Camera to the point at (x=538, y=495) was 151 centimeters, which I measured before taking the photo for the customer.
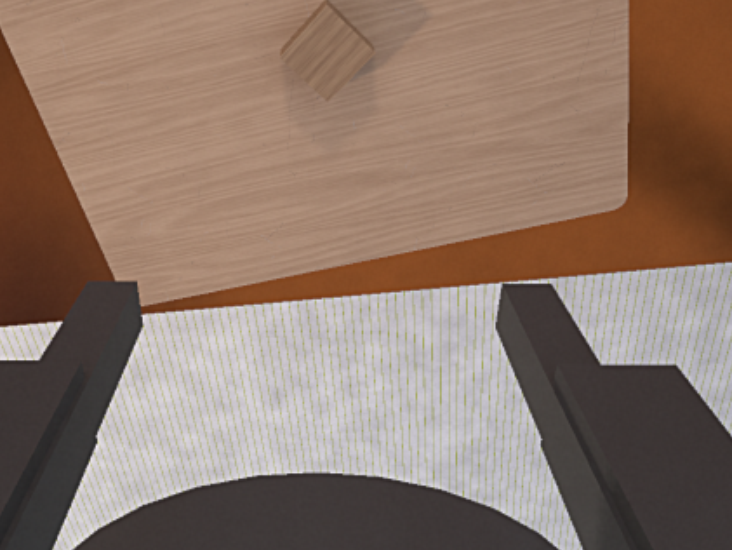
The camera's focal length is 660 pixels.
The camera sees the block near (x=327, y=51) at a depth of 32 centimeters.
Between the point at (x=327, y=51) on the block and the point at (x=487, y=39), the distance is 9 centimeters.
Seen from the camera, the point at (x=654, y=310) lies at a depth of 126 centimeters.
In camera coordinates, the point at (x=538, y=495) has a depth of 151 centimeters.
